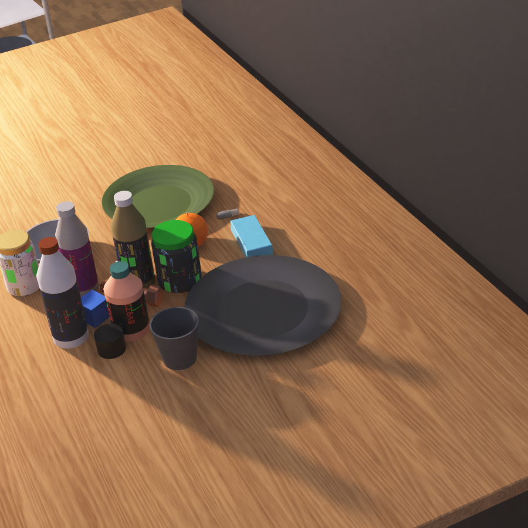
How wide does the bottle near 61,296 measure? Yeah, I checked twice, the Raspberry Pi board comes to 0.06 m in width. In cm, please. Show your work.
Distance from the camera ~ 163.6 cm
Edges: (41, 297), (78, 287)
Size in the image = sqrt((78 - 41)**2 + (297 - 287)**2) = 38 px
Focal length ~ 1030 px
Real size = distance from the camera * size in the image / focal length = 163.6 * 38 / 1030 = 6.0 cm
